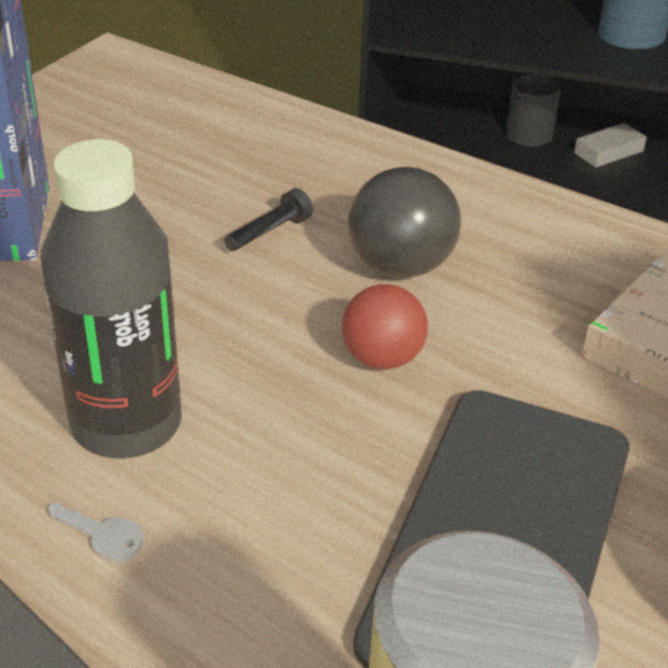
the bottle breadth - 50 mm.
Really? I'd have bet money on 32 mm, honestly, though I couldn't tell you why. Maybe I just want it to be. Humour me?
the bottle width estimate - 50 mm.
